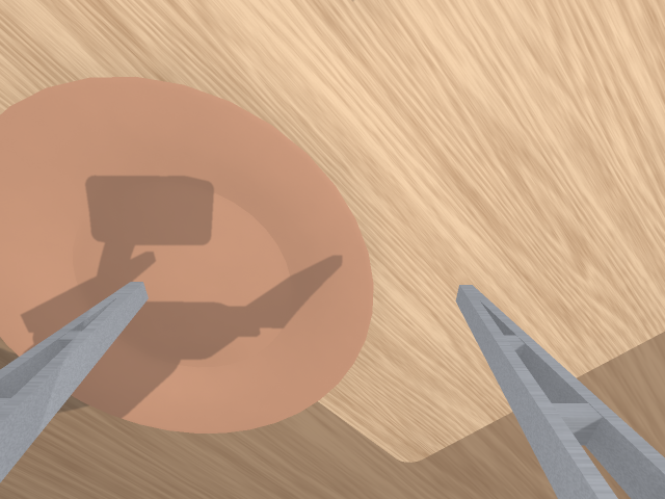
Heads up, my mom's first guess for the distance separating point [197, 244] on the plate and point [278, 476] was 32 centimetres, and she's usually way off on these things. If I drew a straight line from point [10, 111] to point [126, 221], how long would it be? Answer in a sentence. The distance is about 6.9 centimetres.
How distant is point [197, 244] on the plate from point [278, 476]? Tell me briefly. ~24.6 centimetres
